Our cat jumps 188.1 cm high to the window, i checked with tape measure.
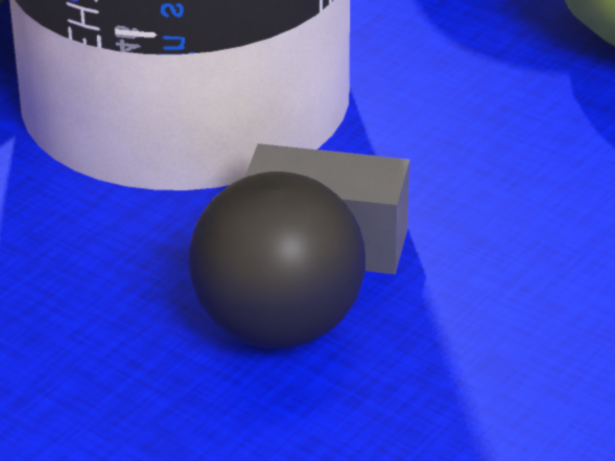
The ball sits 46.1 cm from the camera.
